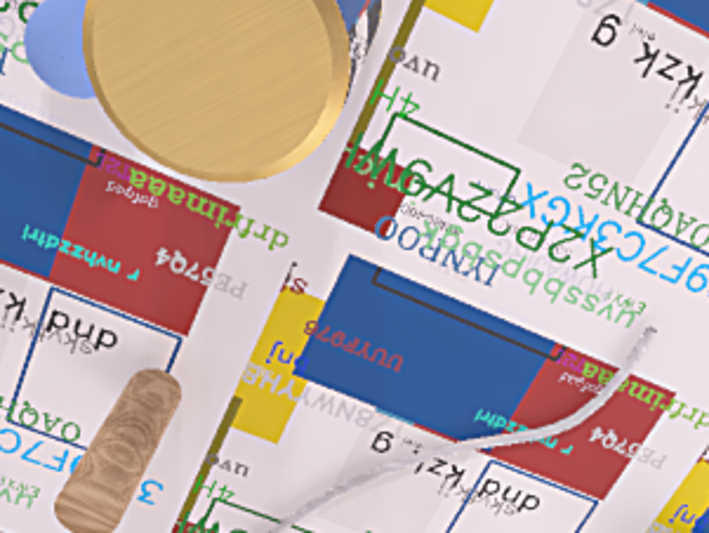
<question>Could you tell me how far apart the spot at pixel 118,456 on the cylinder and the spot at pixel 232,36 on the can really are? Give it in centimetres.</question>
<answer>19.7 cm</answer>
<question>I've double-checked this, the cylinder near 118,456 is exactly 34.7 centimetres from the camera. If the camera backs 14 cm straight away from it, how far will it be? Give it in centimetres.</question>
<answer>48.7 cm</answer>
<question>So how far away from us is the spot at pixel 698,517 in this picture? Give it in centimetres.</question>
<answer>40.9 cm</answer>
